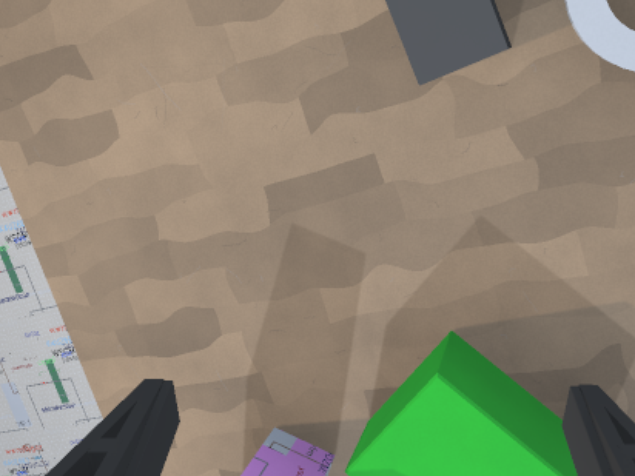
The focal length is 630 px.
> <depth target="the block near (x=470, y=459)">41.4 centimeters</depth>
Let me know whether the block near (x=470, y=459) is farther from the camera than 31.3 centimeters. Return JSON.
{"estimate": true}
